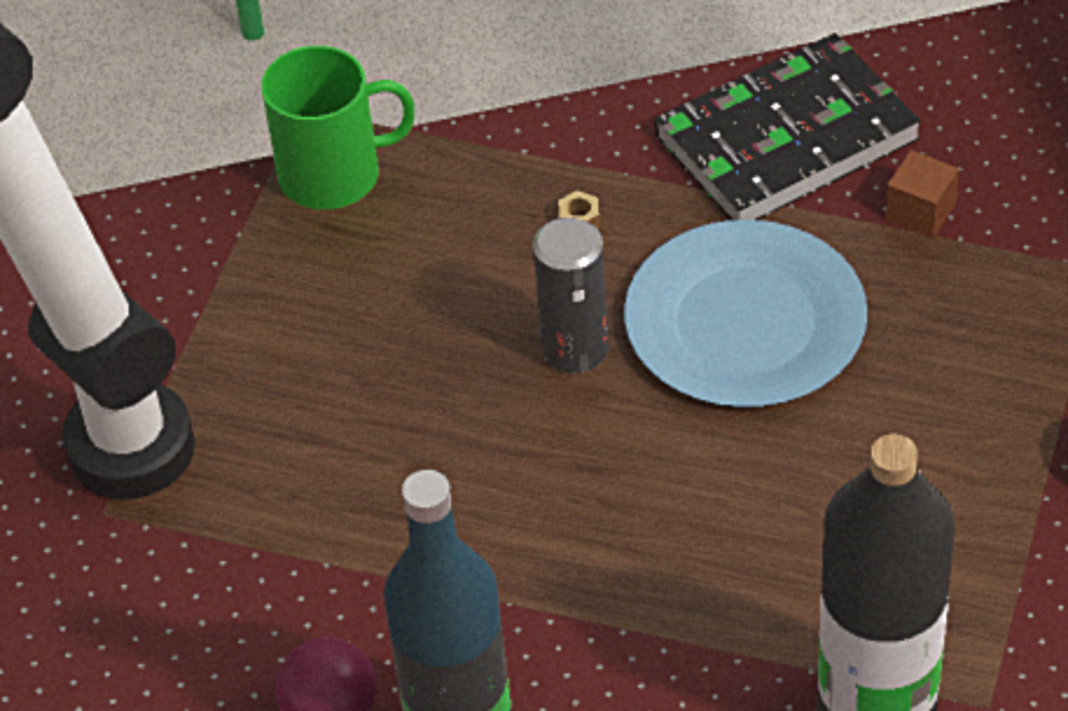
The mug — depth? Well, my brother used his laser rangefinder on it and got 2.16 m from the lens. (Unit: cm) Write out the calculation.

Depth = 216.0 cm (given)
Answer: 216.0 cm
